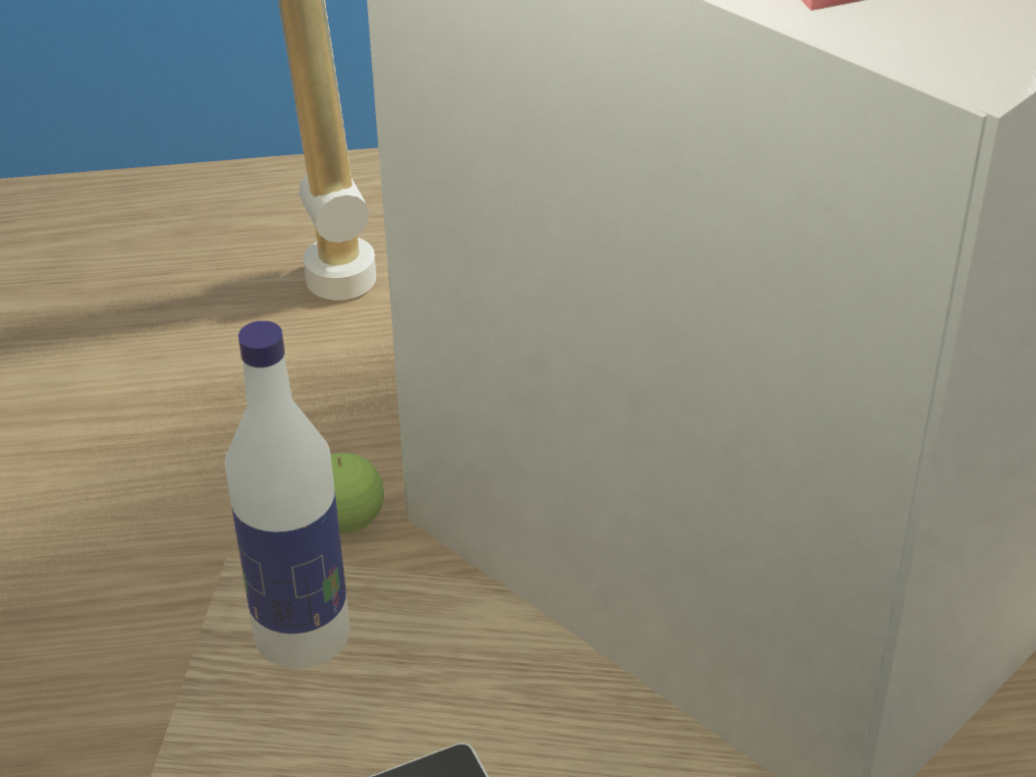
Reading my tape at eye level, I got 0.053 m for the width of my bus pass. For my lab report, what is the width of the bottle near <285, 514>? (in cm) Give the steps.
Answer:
Depth ≈ 125.6 cm
Edge pixels: (230, 500), (334, 488)
Span in the image = √((334 - 230)² + (500 - 488)²) = 105 px
Focal length ≈ 1750 px
Real span = depth · span in the image / focal length = 125.6 · 105 / 1750 = 7.5 cm
